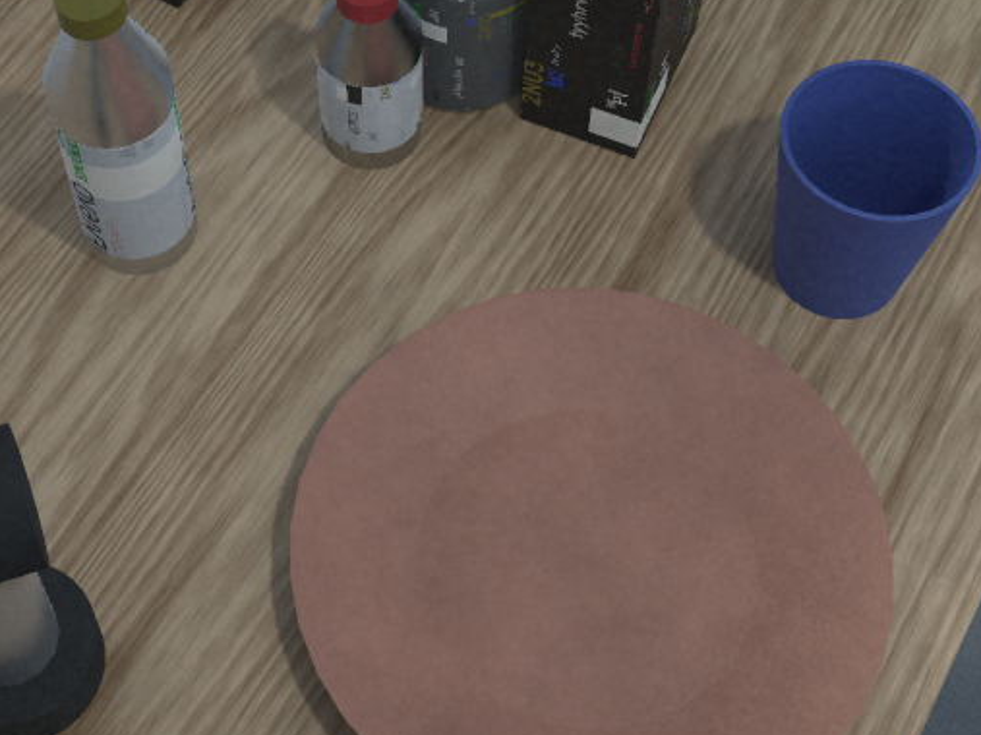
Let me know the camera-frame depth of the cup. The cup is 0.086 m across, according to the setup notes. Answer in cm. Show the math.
Real span ≈ 8.6 cm, as given
Opposite edges: (776, 184), (963, 195)
Span in pixels = √((963 − 776)² + (195 − 184)²) = 187 px
Focal length ≈ 1820 px
Depth = focal length × real span / span in pixels = 1820 × 8.6 / 187 = 83.7 cm
